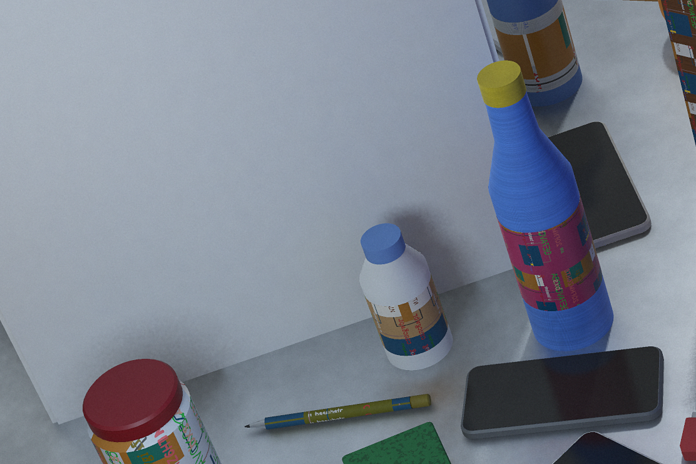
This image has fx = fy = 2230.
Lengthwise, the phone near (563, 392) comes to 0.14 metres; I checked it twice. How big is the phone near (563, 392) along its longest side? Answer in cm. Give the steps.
Actual span ≈ 14.0 cm (as stated)
Answer: 14.0 cm
